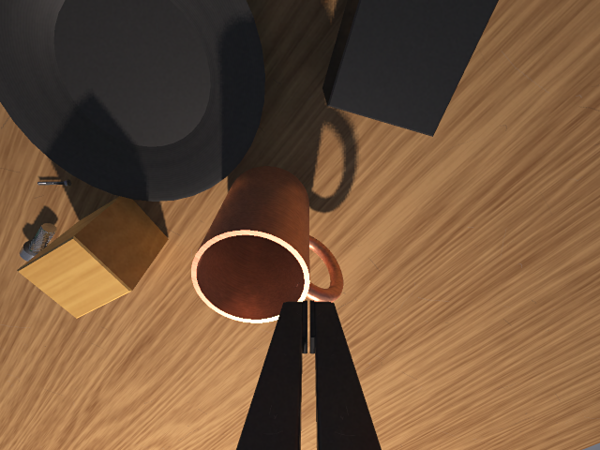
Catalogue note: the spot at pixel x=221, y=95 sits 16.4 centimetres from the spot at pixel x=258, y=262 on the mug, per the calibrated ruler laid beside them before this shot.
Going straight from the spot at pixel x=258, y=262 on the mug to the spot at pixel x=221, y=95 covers 16.4 centimetres.
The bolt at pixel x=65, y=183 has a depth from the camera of 34.1 centimetres.
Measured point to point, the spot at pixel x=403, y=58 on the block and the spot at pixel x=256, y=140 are 16.3 centimetres apart.
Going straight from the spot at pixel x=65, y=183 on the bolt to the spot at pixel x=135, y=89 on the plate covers 13.5 centimetres.
